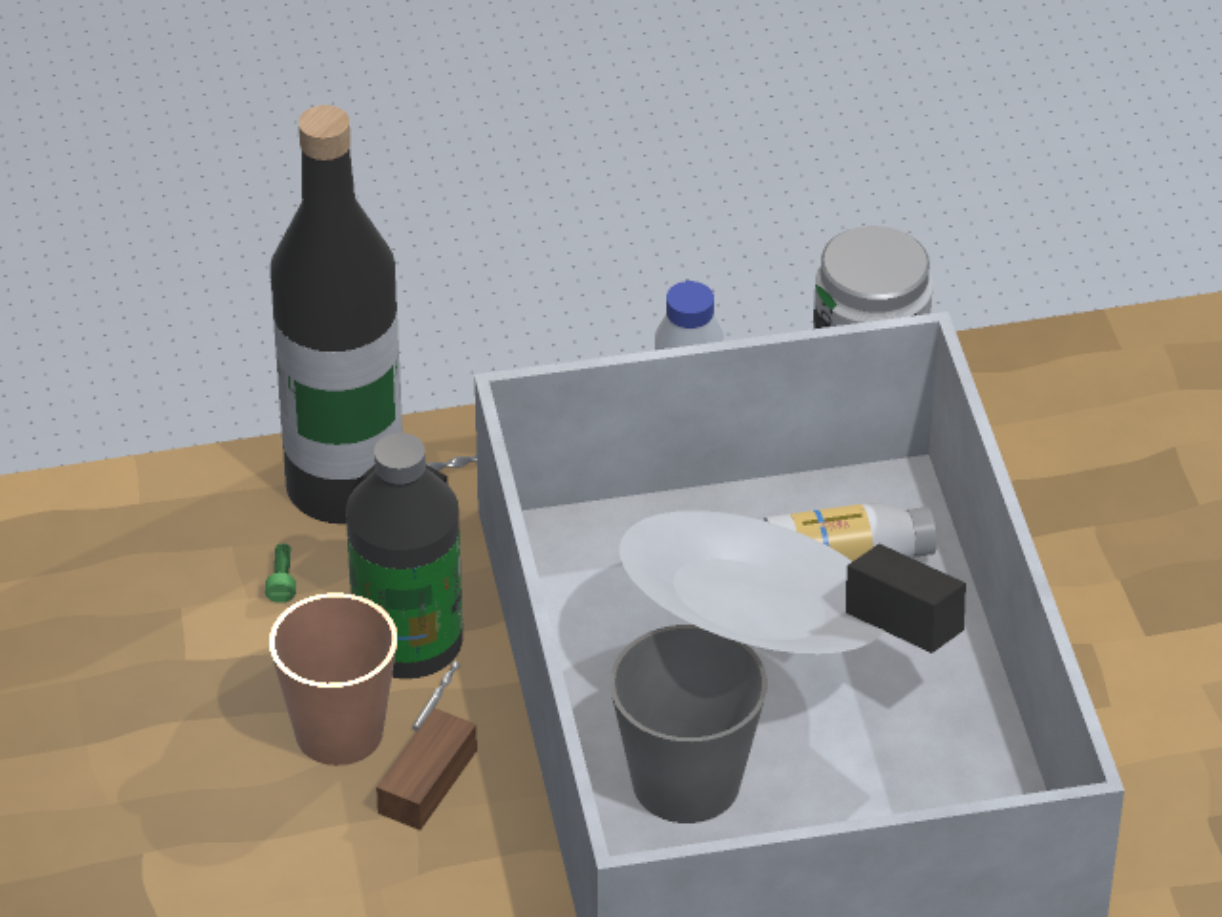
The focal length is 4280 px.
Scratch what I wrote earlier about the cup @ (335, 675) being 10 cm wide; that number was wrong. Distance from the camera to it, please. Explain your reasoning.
Physical size ≈ 6.5 cm
Opposite edges: (279, 680), (390, 680)
Size in pixels = 390 - 279 = 111 px
Distance from the camera = focal length * physical size / size in pixels = 4280 * 6.5 / 111 = 250.6 cm
